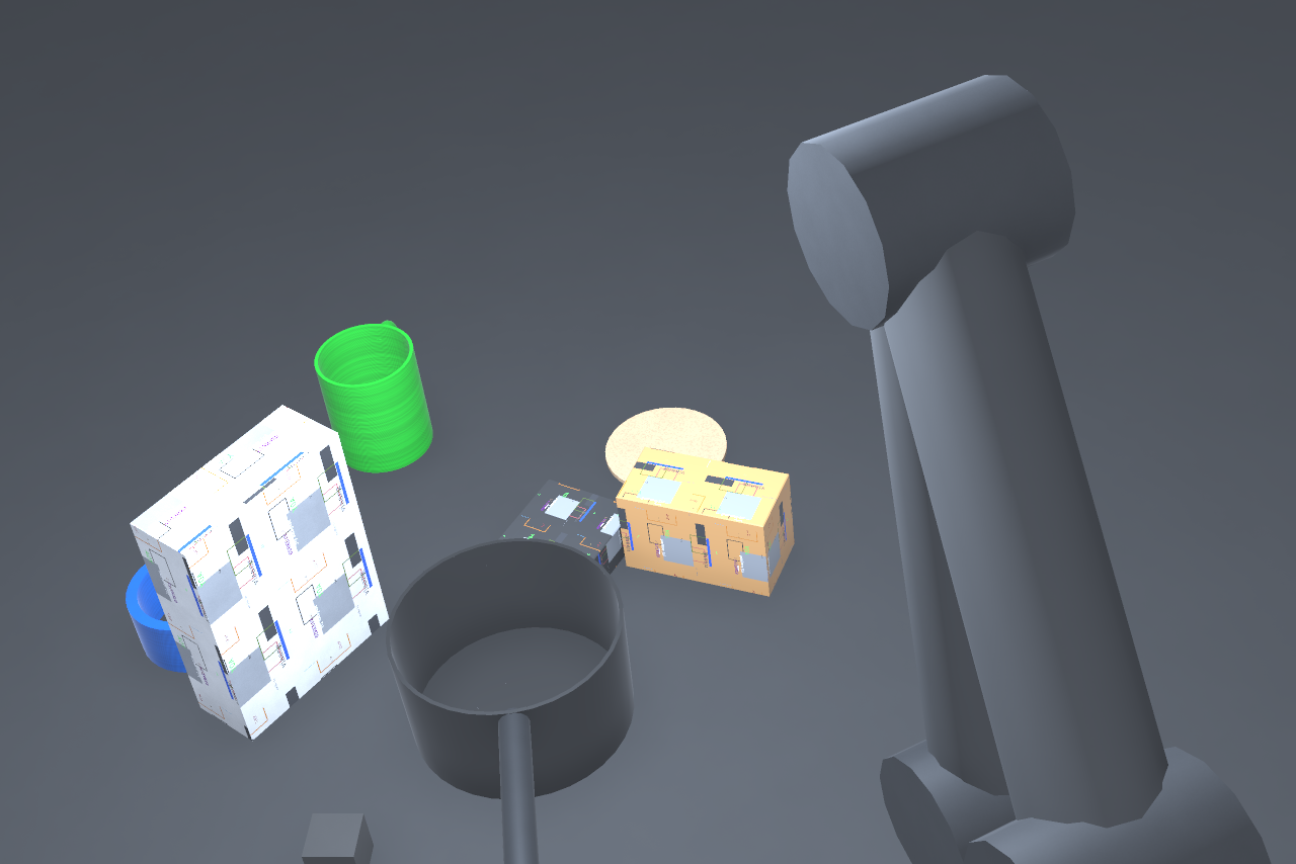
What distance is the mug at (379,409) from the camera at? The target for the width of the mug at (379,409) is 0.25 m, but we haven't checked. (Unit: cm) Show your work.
Real size ≈ 8.0 cm
Opposite edges: (327, 410), (422, 386)
Size in pixels = √((422 − 327)² + (410 − 386)²) = 98 px
Focal length ≈ 1970 px
Distance from the camera = focal length × real size / size in pixels = 1970 × 8.0 / 98 = 160.8 cm
